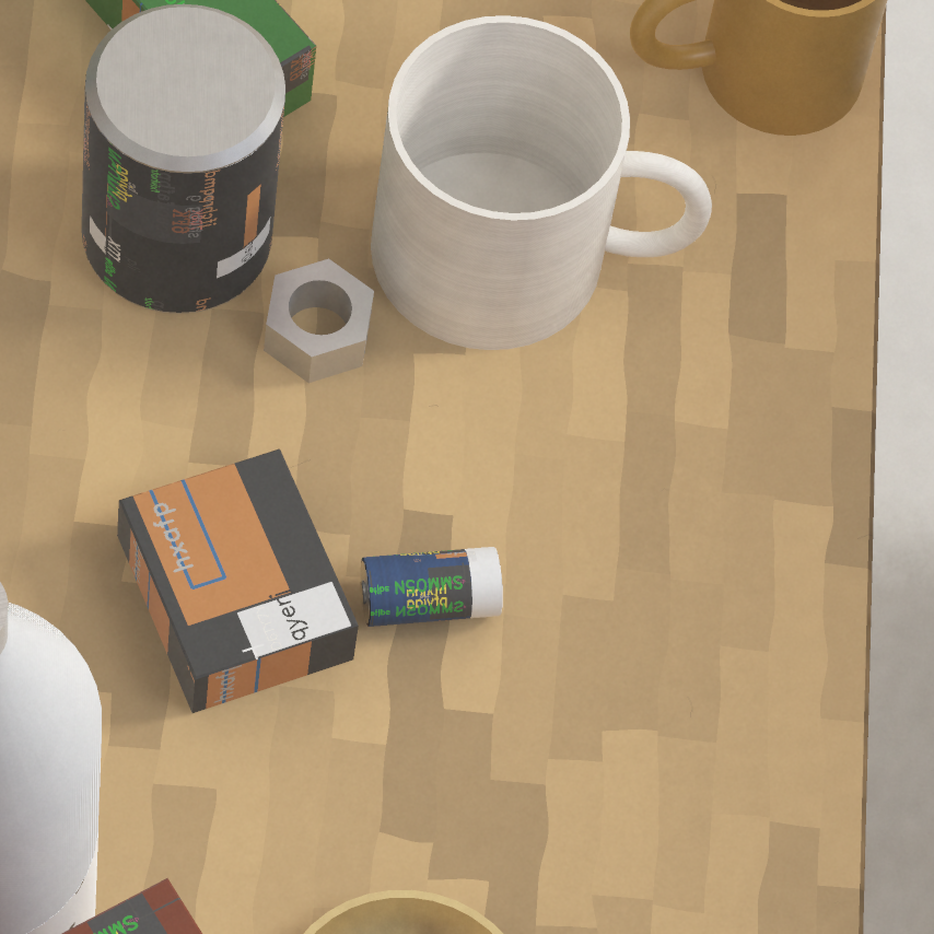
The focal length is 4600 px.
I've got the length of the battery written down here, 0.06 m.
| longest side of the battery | 0.06 m. |
